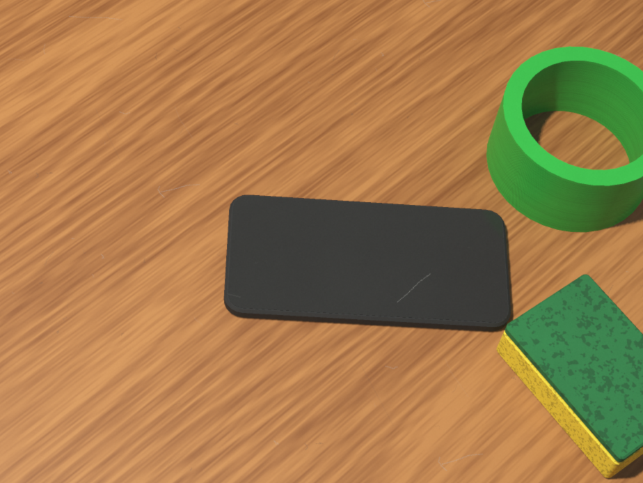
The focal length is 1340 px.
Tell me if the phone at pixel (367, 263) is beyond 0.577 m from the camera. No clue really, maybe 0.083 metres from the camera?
yes
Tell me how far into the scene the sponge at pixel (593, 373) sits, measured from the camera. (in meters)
Close to 0.688 m.
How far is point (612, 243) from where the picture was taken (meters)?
Maybe 0.765 m.
